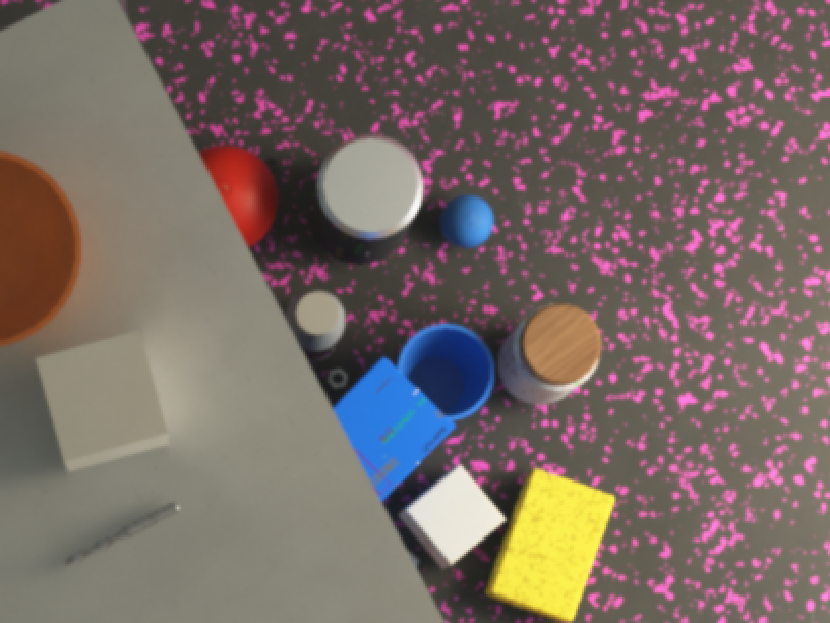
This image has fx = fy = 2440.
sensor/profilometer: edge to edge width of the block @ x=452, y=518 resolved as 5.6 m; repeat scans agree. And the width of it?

About 5.6 cm, going by the photo. Is 5.6 m a typo?

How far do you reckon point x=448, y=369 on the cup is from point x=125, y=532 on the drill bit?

66.3 cm

